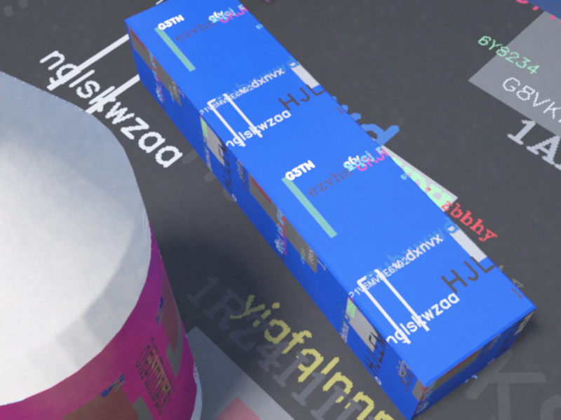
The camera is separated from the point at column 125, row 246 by 13.2cm.
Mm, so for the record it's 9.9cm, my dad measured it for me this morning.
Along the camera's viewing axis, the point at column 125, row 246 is 9.9cm out.
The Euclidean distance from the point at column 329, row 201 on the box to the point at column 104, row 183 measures 8.6cm.
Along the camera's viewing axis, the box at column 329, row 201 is 17.6cm out.
